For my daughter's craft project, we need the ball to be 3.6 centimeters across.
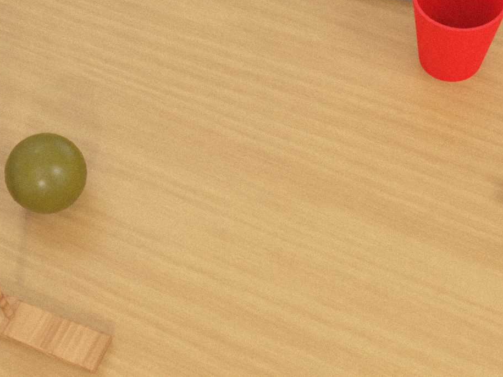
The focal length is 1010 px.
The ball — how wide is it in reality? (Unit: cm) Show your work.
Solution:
Depth ~ 81.6 cm
Edge pixels: (16, 144), (74, 202)
Span in the image = sqrt((74 - 16)**2 + (202 - 144)**2) = 82 px
True span = depth * span in the image / focal length = 81.6 * 82 / 1010 = 6.6 cm
